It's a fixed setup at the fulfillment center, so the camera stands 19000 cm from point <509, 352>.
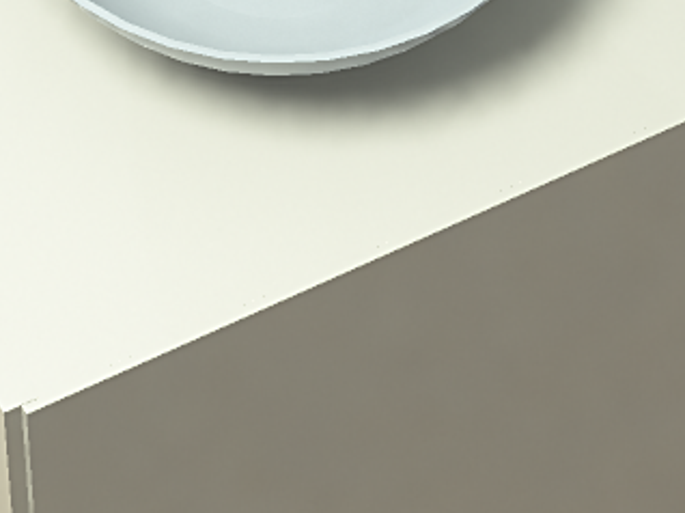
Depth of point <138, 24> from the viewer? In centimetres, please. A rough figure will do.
141 cm
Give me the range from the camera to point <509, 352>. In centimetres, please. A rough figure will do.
I think there's been a mix-up: it looks like 146 cm, not 19000 cm.
